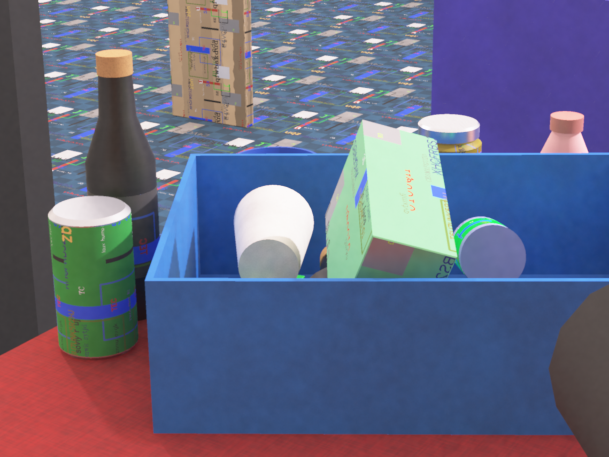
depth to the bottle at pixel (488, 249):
103 centimeters
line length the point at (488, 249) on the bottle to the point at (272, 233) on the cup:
17.8 centimeters
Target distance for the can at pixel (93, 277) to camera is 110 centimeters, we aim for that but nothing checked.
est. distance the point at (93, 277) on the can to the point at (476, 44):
76.3 centimeters
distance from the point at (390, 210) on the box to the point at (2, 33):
136.6 centimeters
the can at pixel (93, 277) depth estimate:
101.2 centimeters
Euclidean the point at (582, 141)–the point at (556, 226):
8.2 centimeters
